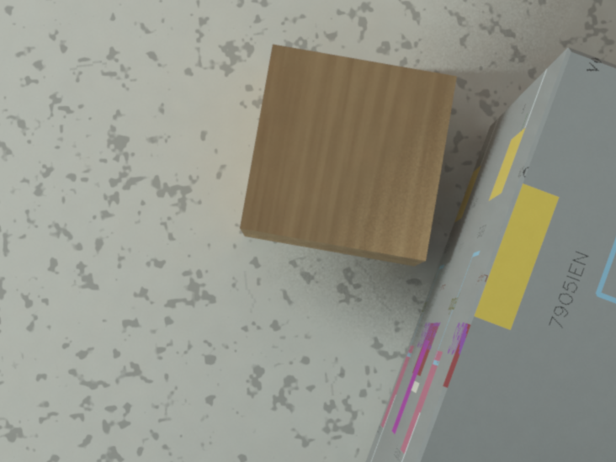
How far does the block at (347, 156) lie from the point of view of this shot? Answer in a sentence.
Measured from the camera, the block at (347, 156) is 0.476 m away.
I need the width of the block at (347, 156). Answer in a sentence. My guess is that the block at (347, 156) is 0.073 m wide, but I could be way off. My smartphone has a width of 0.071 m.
The width across the block at (347, 156) works out to 0.046 m.
